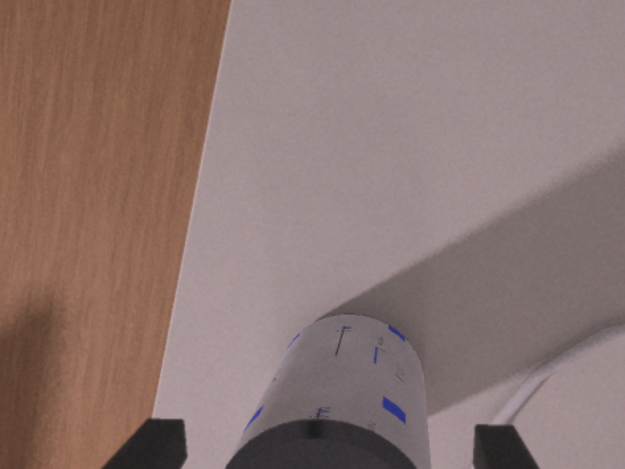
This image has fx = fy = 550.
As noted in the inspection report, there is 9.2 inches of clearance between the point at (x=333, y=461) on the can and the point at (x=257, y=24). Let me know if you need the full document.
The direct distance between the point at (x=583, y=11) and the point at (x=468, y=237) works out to 5.3 inches.
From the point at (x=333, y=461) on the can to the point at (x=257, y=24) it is 9.2 inches.
